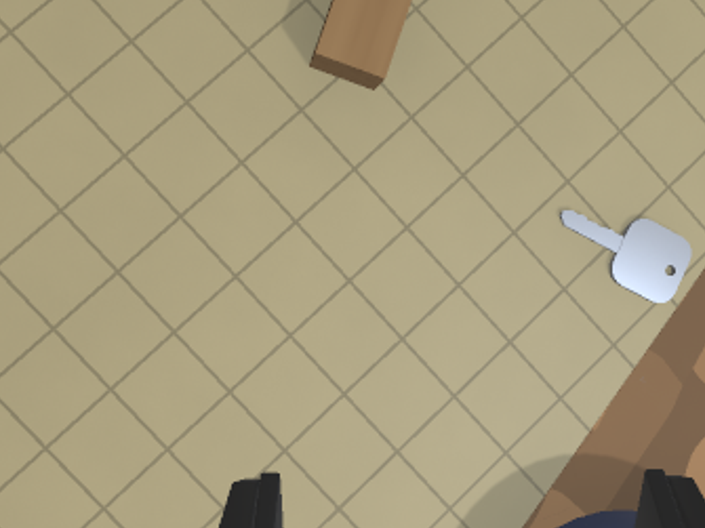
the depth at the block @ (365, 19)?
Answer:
Roughly 335 mm.
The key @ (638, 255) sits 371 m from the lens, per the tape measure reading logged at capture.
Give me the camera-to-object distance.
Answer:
That 371 m doesn't fit this picture. I'd estimate 371 mm.
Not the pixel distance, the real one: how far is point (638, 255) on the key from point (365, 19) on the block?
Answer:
Roughly 132 mm.
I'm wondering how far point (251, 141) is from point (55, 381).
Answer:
Roughly 103 mm.
